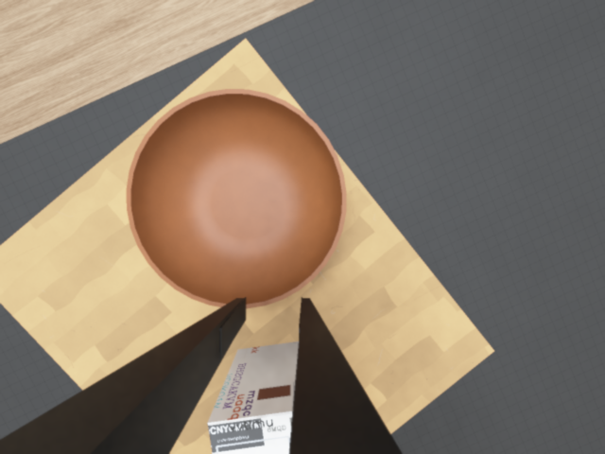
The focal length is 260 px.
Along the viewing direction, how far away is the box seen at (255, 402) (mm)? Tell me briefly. 153mm or so.
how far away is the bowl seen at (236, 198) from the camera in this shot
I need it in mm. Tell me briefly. 207mm from the camera.
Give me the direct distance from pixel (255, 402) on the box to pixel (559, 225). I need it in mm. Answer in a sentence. It comes to 274mm.
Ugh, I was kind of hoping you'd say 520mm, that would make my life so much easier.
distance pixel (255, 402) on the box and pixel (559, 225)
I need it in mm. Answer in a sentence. The distance is about 274mm.
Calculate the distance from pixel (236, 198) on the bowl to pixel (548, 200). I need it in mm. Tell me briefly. Close to 259mm.
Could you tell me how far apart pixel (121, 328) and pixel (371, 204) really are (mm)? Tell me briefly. About 229mm.
